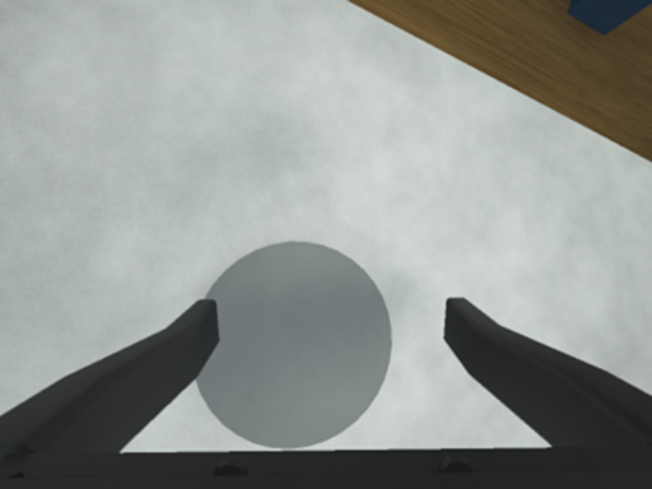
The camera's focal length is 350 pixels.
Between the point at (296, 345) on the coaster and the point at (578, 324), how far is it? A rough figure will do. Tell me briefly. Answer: Somewhere around 17 centimetres.
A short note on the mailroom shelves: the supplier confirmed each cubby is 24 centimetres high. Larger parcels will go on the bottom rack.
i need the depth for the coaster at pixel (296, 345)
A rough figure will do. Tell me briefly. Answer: 17 centimetres.
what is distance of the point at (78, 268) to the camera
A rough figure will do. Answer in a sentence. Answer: It's 15 centimetres away.
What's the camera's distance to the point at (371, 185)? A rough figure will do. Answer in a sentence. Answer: The camera is 19 centimetres from the point at (371, 185).
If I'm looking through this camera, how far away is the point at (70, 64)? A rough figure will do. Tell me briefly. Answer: 16 centimetres.
